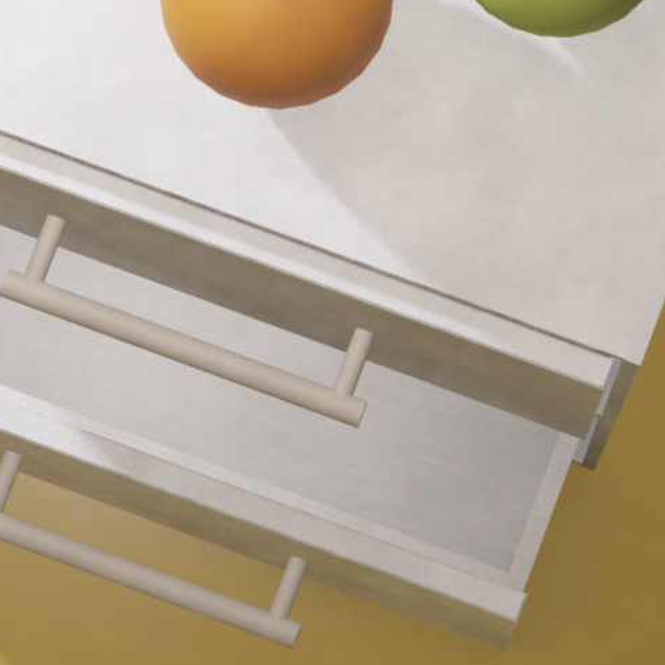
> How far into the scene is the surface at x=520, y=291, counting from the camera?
The surface at x=520, y=291 sits 1.51 m from the camera.
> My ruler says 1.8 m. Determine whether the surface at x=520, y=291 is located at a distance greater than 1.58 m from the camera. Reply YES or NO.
YES
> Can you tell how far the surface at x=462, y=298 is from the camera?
The z-distance from the camera to the surface at x=462, y=298 is 1.8 m.
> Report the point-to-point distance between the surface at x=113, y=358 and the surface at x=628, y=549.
The Euclidean distance from the surface at x=113, y=358 to the surface at x=628, y=549 measures 0.28 m.
